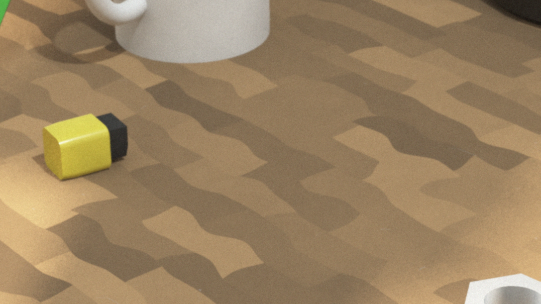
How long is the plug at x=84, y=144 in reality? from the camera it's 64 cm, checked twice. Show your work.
Depth ≈ 64.0 cm (given)
Endpoints: (44, 155), (127, 133)
Apparent size = √((127 − 44)² + (155 − 133)²) = 86 px
Focal length ≈ 1590 px
True size = depth × apparent size / focal length = 64.0 × 86 / 1590 = 3.5 cm
